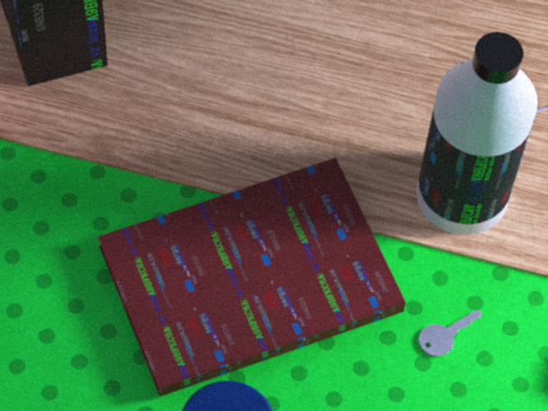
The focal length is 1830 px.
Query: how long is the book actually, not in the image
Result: 17.8 cm.
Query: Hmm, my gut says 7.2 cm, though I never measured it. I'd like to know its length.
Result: 17.8 cm.
